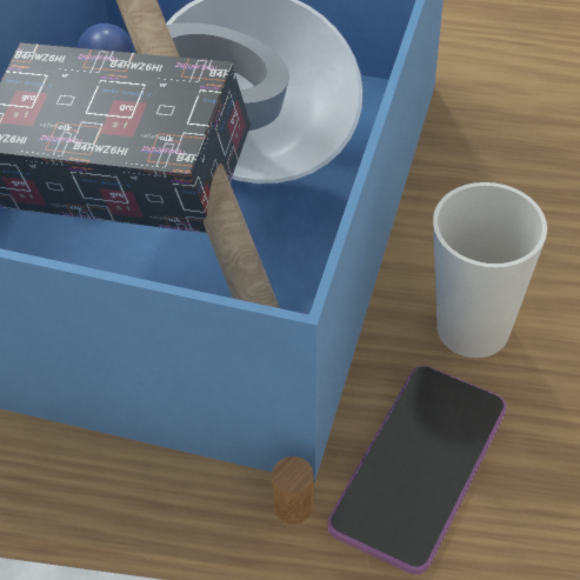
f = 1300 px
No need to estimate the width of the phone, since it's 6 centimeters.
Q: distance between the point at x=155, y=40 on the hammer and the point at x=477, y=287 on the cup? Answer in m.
0.225 m

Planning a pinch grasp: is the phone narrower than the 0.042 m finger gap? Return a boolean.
false

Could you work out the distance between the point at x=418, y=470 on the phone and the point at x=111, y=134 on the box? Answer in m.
0.251 m

